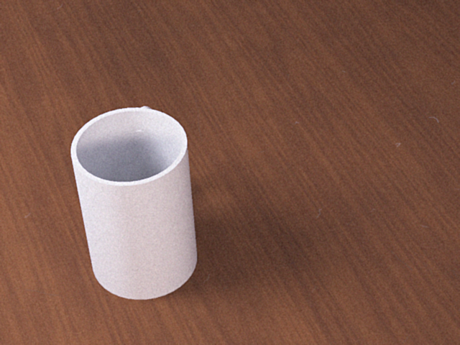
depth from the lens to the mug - 27.2 inches.
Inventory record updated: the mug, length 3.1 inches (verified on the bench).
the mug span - 3.1 inches.
